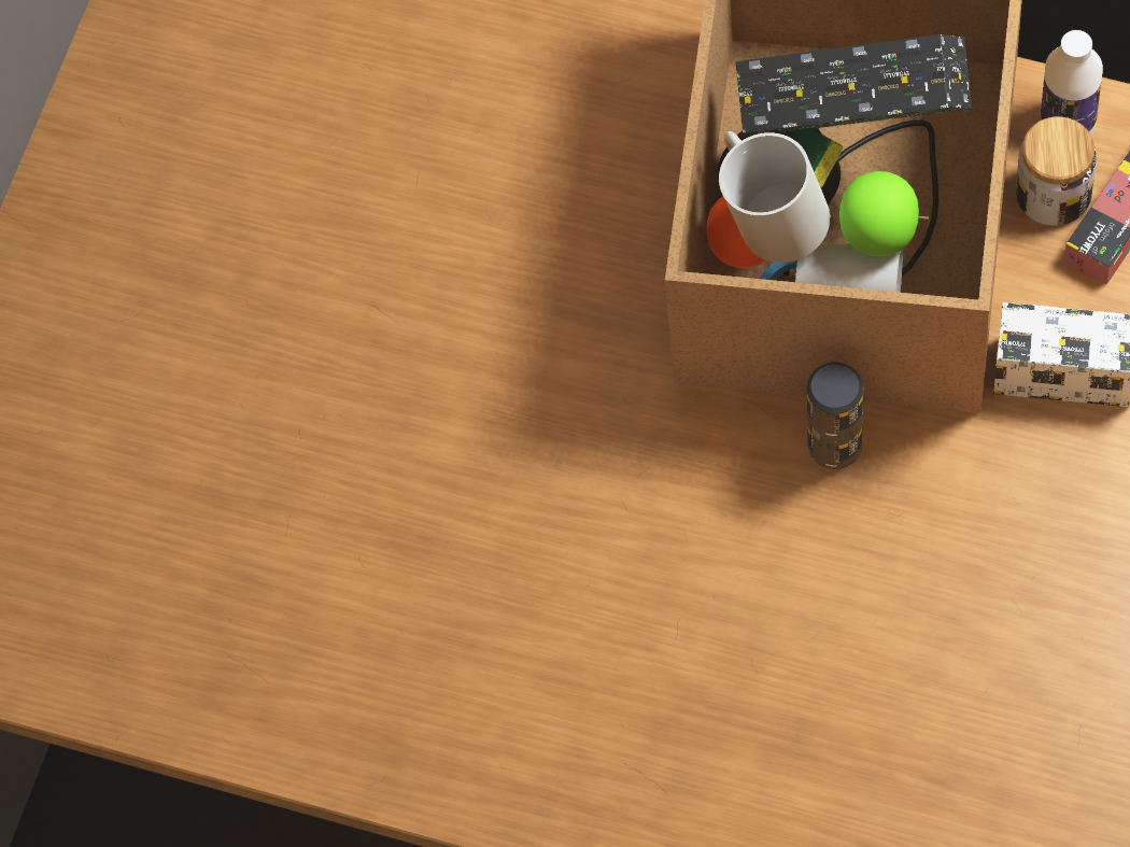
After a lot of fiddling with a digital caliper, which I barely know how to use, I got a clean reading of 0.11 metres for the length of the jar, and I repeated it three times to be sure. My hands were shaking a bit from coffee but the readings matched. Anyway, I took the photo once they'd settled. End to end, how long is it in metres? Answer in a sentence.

That's given as 0.11 metres.

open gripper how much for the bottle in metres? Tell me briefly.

0.06 metres

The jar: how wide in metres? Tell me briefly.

0.07 metres wide.

